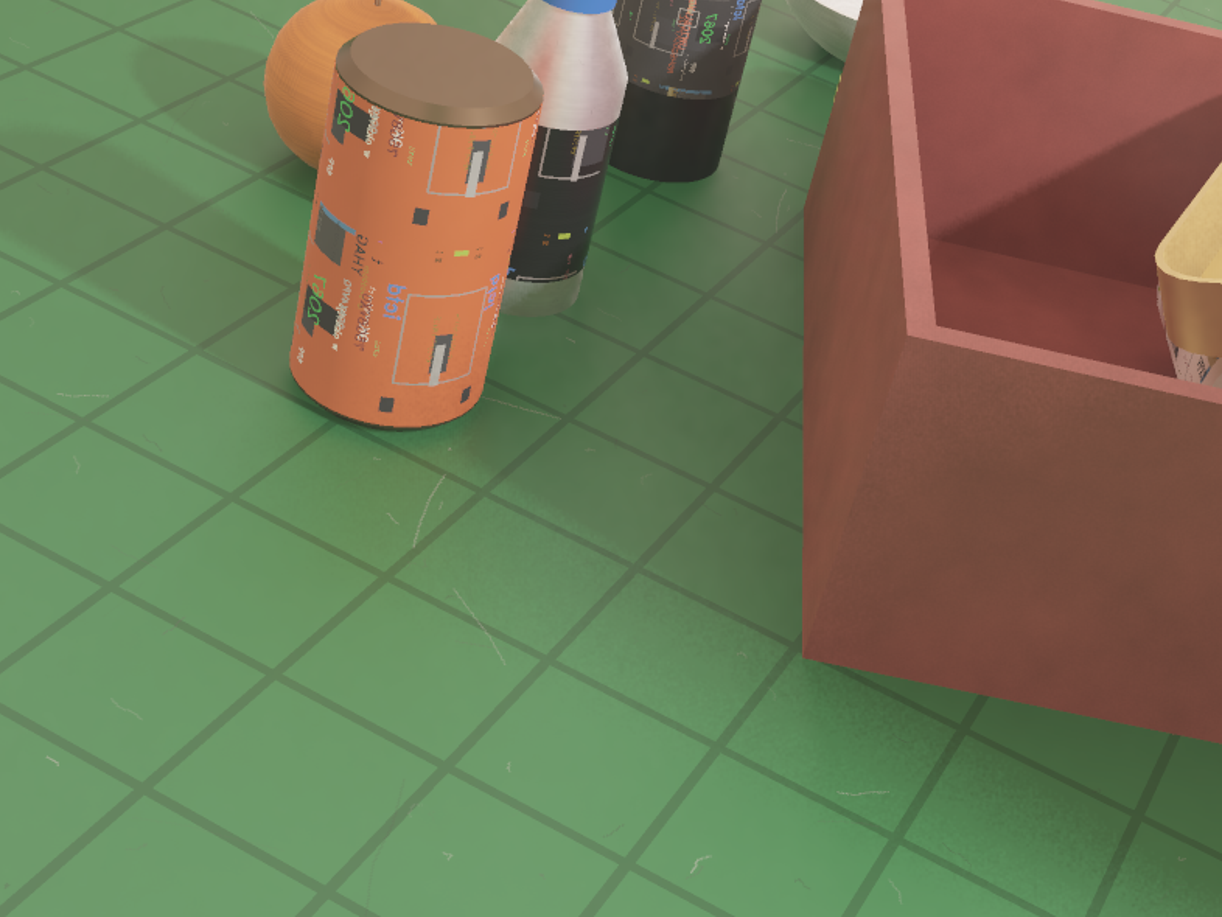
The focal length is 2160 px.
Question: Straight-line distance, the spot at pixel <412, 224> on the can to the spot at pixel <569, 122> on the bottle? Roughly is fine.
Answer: 0.1 meters.

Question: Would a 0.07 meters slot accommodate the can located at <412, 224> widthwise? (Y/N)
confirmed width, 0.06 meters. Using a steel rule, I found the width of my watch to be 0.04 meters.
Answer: Y.

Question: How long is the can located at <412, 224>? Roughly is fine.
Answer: 0.13 meters.

